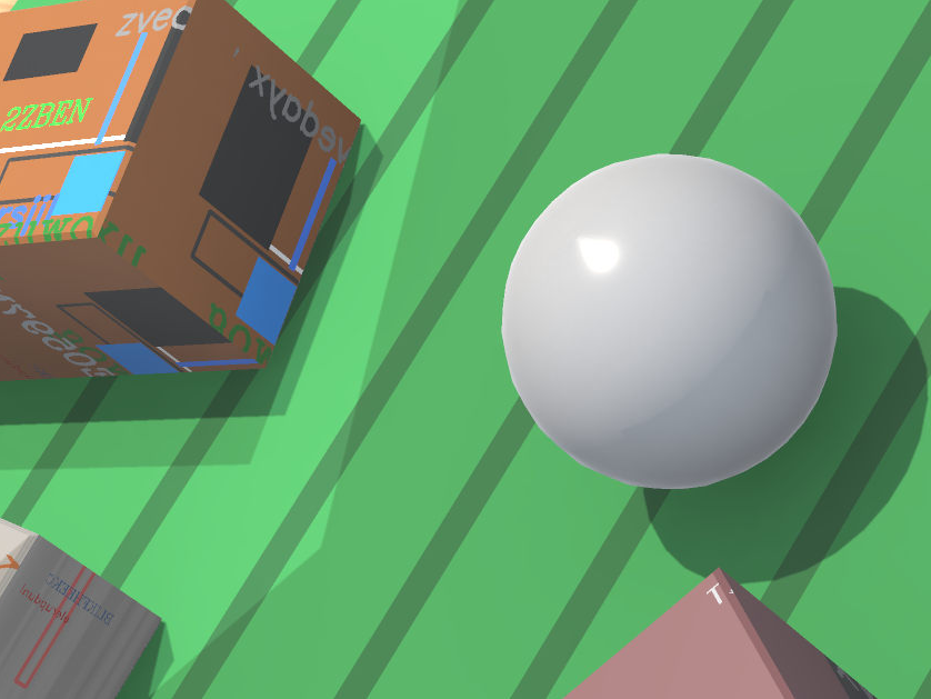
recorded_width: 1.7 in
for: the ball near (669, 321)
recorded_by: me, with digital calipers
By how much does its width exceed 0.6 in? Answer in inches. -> 1.1 in.
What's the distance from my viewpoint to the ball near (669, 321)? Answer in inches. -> 16.7 in.
